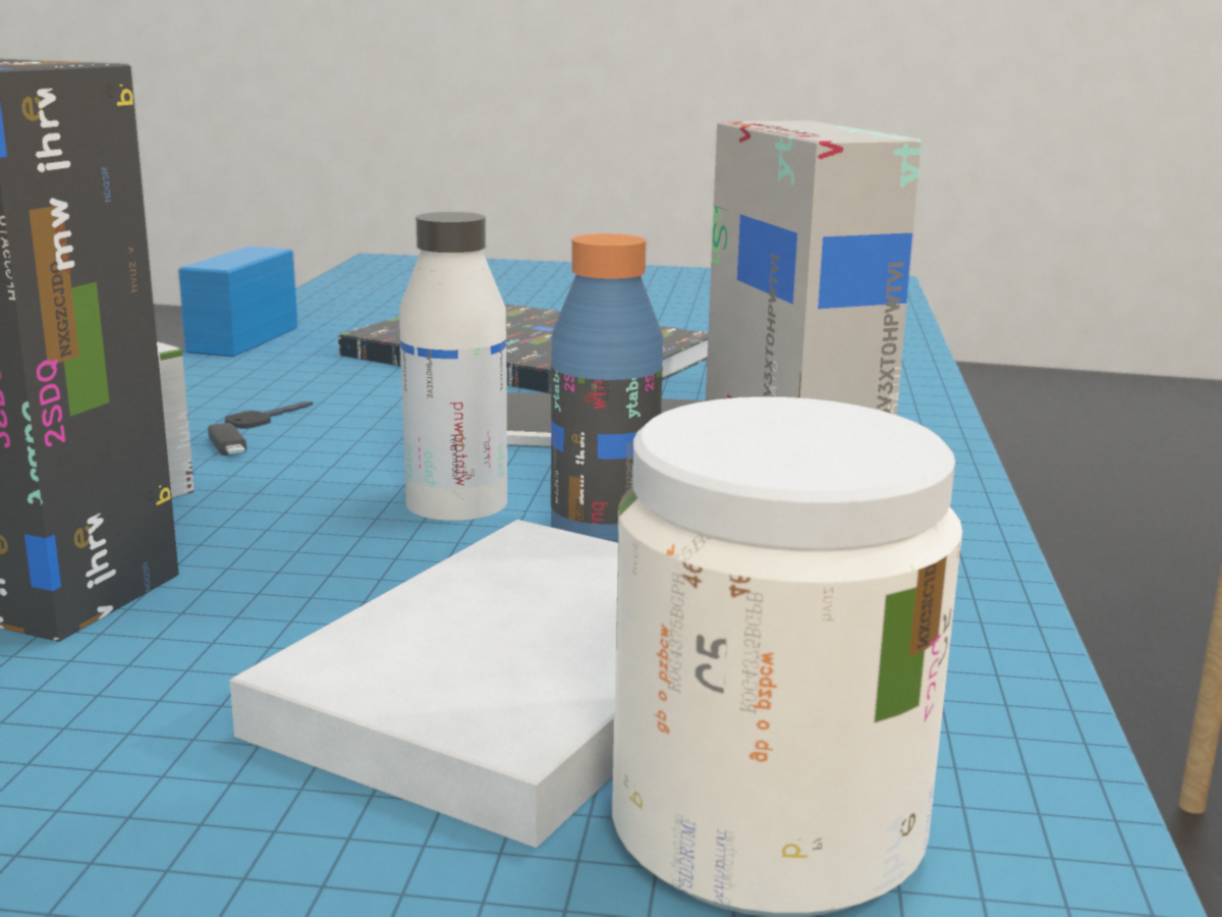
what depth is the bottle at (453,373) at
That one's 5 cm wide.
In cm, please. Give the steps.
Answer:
Real size = 5.0 cm (from the question)
Endpoints: (402, 366), (506, 365)
Size in pixels = √((506 − 402)² + (366 − 365)²) = 104 px
Focal length ≈ 1330 px
Distance = focal length × real size / size in pixels = 1330 × 5.0 / 104 = 63.9 cm
